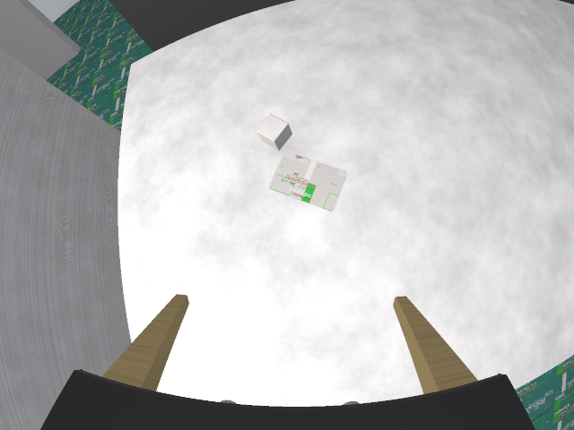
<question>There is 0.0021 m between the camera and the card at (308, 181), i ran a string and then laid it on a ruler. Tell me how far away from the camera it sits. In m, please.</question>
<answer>That 0.0021 m doesn't fit this picture. I'd estimate 0.337 m.</answer>
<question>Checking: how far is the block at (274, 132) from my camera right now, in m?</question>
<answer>Close to 0.329 m.</answer>
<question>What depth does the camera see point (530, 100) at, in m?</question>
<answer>Roughly 0.295 m.</answer>
